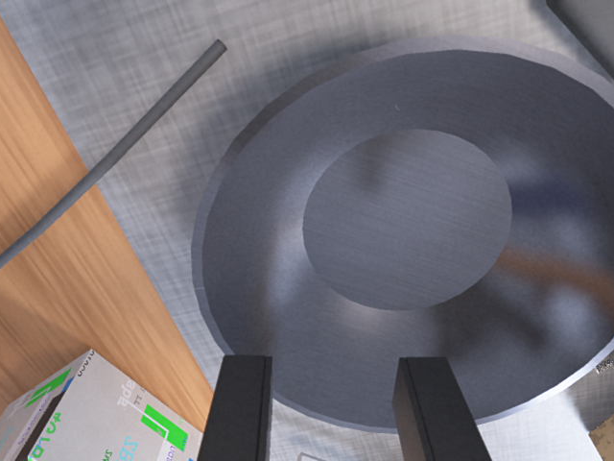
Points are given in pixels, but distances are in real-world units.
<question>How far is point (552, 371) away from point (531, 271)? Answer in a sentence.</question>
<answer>I'd say 3.3 centimetres.</answer>
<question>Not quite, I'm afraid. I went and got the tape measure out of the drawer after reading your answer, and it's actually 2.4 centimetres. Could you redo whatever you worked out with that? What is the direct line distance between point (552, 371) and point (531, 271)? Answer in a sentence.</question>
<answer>It's 2.4 centimetres.</answer>
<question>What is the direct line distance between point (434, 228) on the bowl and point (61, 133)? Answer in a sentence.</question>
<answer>It comes to 9.1 centimetres.</answer>
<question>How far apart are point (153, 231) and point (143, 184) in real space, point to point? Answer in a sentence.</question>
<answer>It comes to 1.3 centimetres.</answer>
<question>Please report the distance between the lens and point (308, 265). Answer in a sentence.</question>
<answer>The depth is 12 centimetres.</answer>
